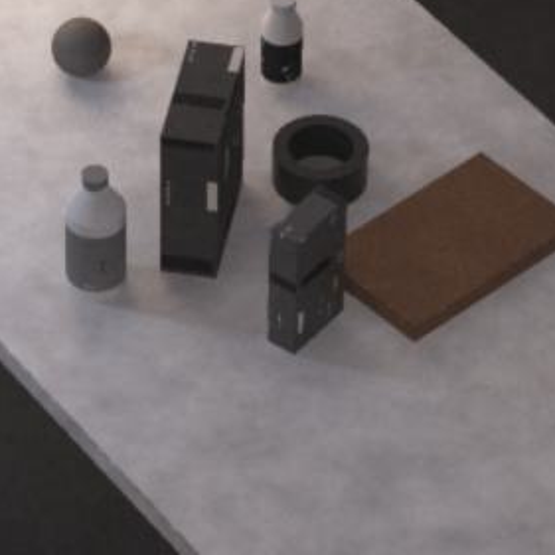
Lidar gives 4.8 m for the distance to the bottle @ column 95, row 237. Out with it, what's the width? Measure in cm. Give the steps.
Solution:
Depth = 480.0 cm (given)
Edge pixels: (66, 233), (125, 233)
Apparent span = 125 - 66 = 59 px
Focal length ~ 4590 px
Real span = depth * apparent span / focal length = 480.0 * 59 / 4590 = 6.2 cm
